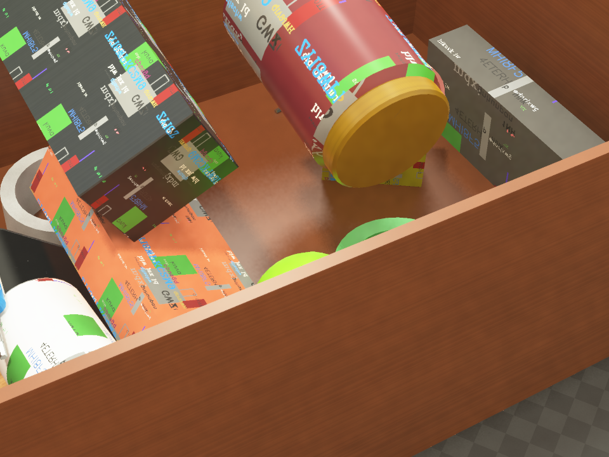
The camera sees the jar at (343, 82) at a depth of 62.8 cm.
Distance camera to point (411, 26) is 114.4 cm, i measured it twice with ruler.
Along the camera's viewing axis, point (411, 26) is 114.4 cm out.
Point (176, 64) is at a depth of 101 cm.
